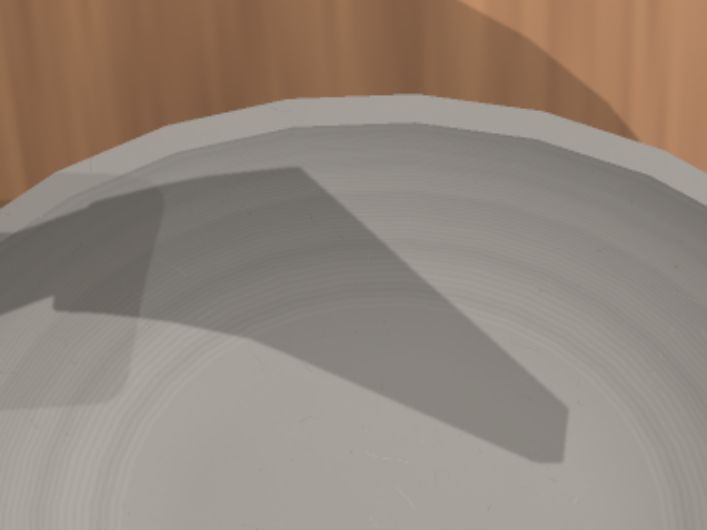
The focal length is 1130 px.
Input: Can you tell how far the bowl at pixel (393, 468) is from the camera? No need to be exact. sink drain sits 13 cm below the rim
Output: 17 cm
